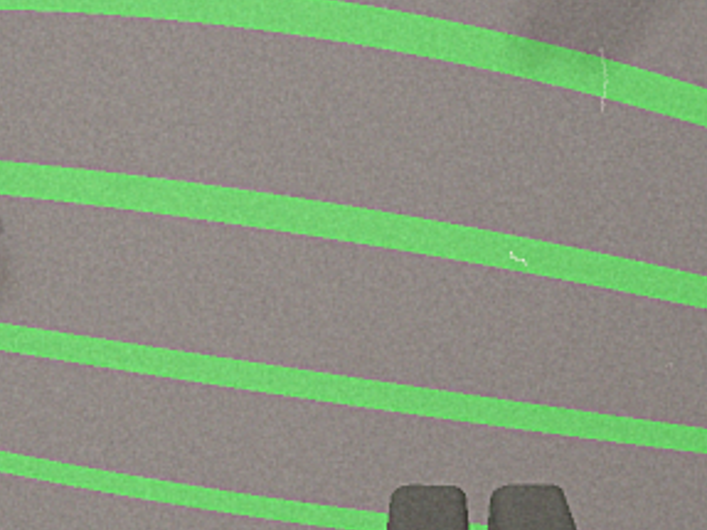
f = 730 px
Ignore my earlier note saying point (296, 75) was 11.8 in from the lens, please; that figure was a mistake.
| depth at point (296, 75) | 6.8 in. |
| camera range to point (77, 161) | 7.2 in. |
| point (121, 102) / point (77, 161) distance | 0.8 in. |
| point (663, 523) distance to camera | 9 in. |
